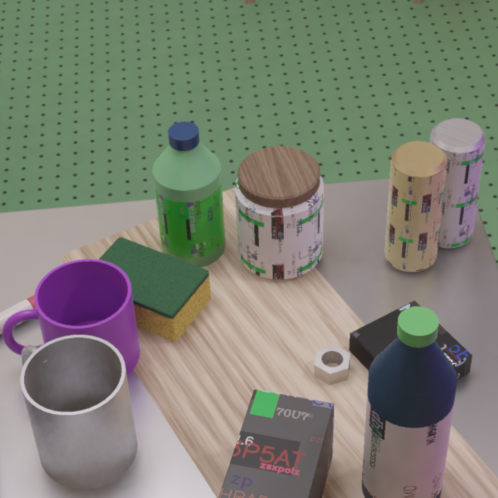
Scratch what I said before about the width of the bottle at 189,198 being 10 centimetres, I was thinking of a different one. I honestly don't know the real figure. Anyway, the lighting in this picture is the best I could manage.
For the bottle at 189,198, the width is 6.6 centimetres.
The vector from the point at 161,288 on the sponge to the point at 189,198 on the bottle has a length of 9.3 centimetres.
